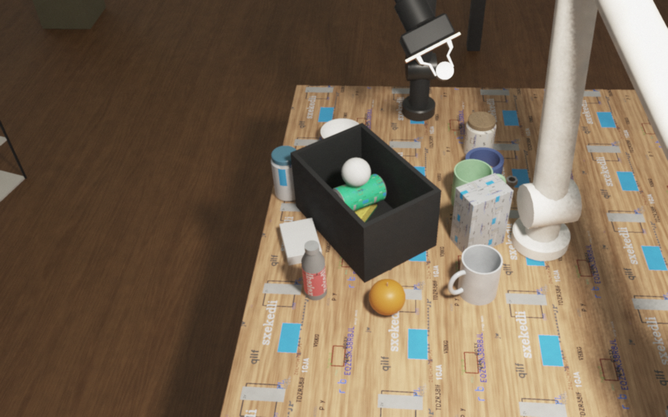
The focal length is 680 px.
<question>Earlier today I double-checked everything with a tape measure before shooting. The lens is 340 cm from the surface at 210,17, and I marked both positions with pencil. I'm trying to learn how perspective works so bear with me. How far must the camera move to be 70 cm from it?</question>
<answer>270 cm</answer>
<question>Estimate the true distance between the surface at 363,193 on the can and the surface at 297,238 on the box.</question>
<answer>16.8 cm</answer>
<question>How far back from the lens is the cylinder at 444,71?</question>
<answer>133.6 cm</answer>
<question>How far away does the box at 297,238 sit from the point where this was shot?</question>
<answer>141.4 cm</answer>
